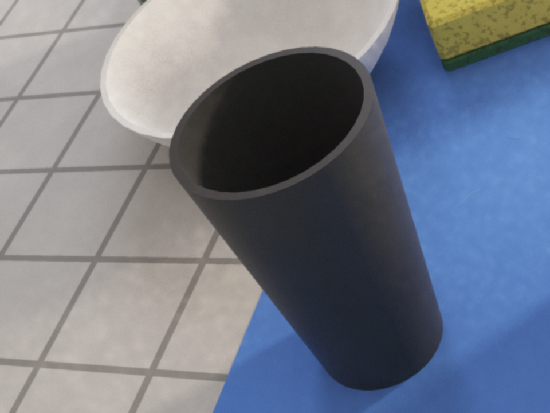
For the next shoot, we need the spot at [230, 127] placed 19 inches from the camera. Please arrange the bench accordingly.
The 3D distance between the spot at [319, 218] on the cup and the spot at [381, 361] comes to 3 inches.
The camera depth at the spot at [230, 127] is 15.1 inches.
